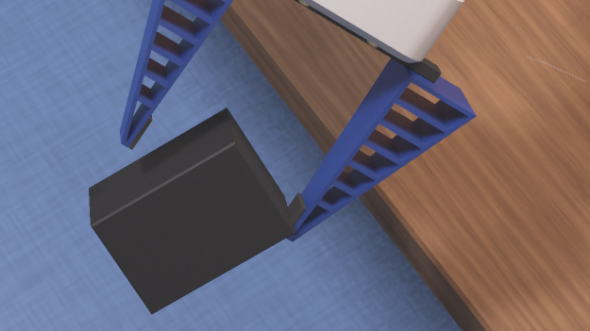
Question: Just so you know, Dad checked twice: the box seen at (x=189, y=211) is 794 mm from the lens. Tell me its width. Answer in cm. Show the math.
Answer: Depth = 79.4 cm (given)
Edge pixels: (112, 256), (265, 167)
Size in the image = √((265 - 112)² + (256 - 167)²) = 177 px
Focal length ≈ 1860 px
Physical size = depth · size in the image / focal length = 79.4 · 177 / 1860 = 7.6 cm
